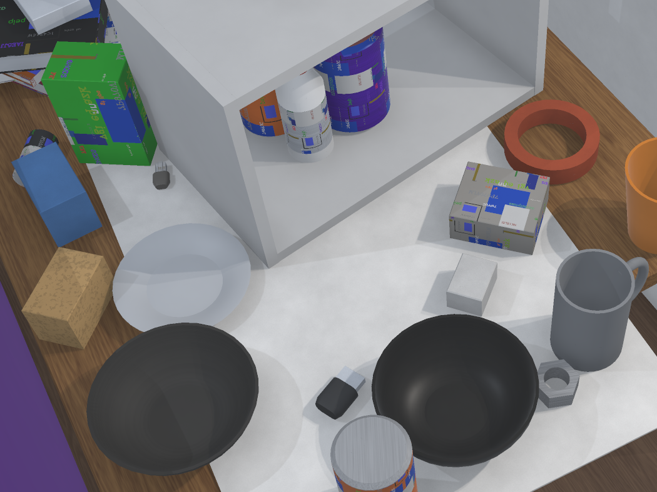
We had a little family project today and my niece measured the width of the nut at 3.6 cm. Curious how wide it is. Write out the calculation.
Physical size ≈ 3.6 cm (from the question)
No estimate is needed, so the answer is 3.6 cm.
